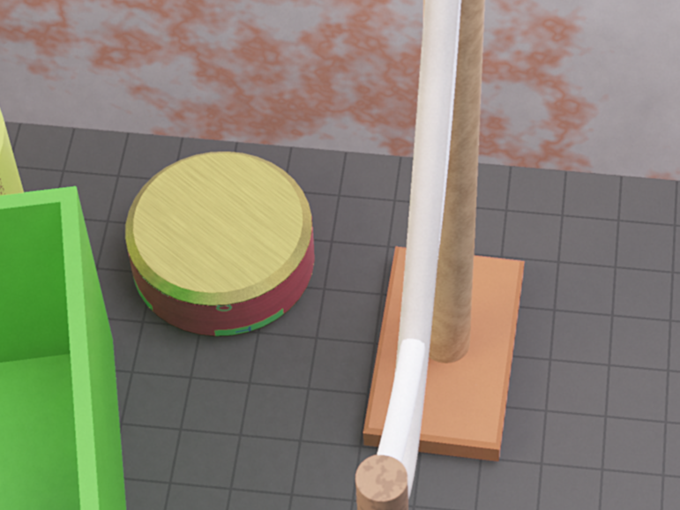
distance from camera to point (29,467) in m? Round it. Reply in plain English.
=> Close to 0.9 m.
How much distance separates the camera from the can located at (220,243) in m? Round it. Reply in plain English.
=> Its depth is about 0.92 m.
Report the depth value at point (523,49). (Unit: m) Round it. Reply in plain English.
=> 1.37 m or so.
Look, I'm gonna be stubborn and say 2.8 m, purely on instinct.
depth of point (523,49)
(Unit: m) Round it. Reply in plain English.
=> The camera is 1.37 m from point (523,49).
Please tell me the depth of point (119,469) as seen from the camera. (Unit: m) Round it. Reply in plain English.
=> 0.88 m or so.
